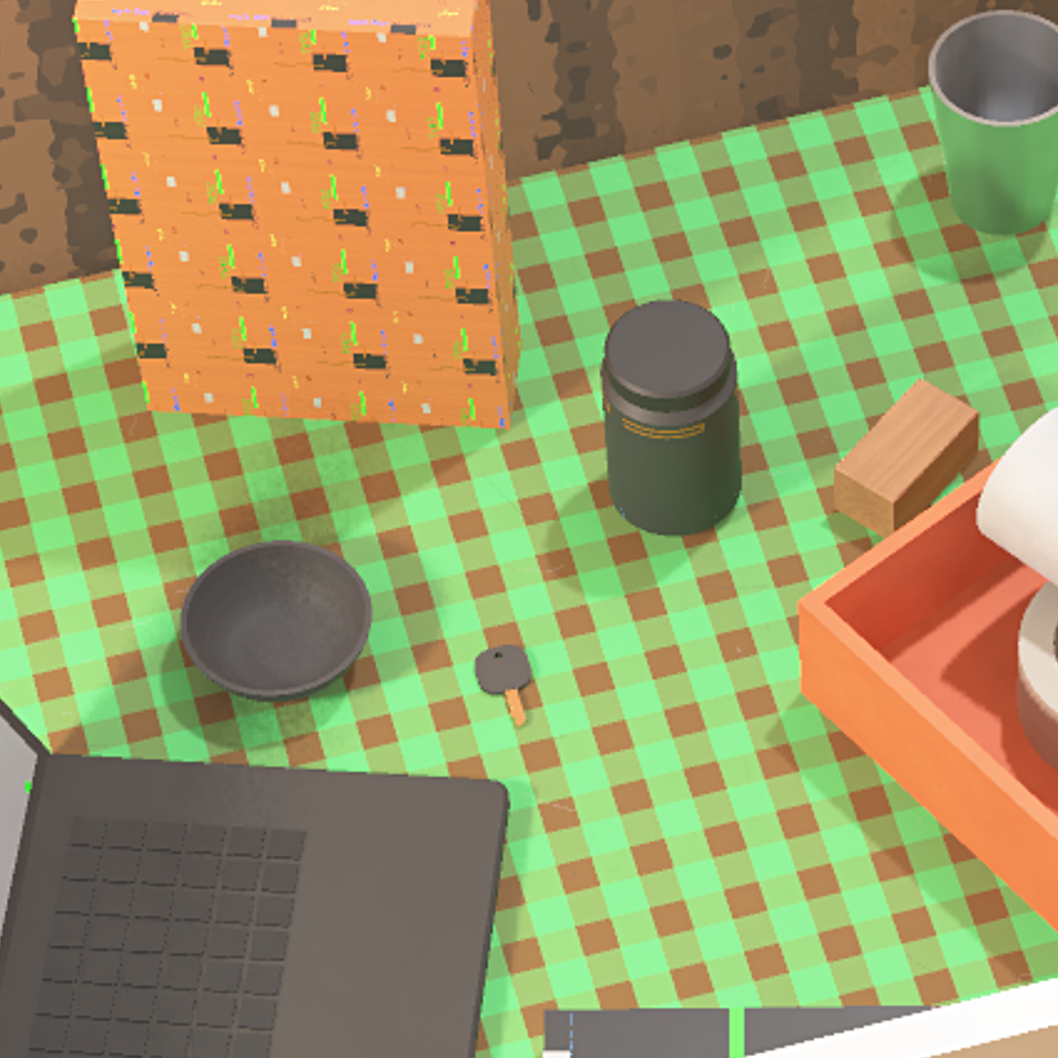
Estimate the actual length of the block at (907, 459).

8 centimetres

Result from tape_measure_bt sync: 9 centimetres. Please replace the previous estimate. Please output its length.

9 centimetres

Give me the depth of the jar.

284 centimetres

